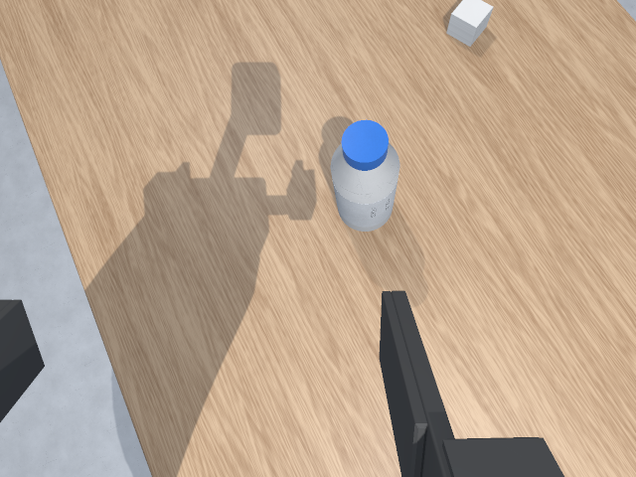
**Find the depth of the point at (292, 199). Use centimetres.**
I'd say 42.4 centimetres.

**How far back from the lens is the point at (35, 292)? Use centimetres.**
About 138.5 centimetres from the camera.

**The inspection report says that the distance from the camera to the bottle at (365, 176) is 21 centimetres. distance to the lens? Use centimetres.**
No need to estimate: it's 21 centimetres.

